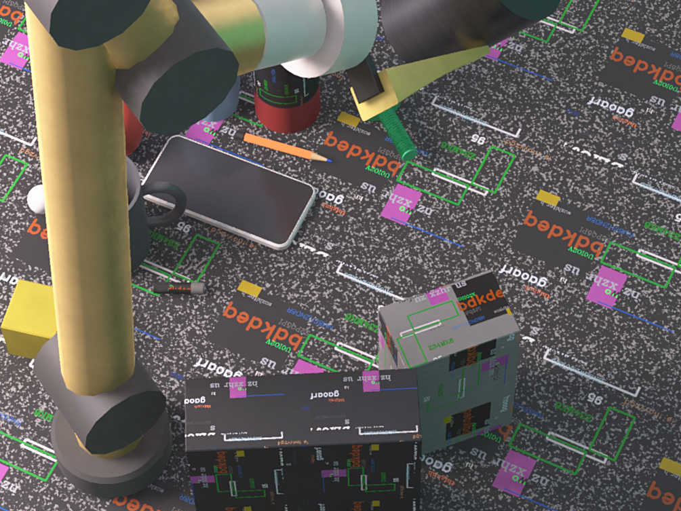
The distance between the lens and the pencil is 2m.
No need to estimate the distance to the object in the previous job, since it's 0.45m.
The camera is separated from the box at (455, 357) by 1.7m.
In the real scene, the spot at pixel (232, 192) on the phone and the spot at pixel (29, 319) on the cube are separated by 0.2m, point to point.
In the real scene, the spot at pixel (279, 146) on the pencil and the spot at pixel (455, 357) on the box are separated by 0.4m, point to point.
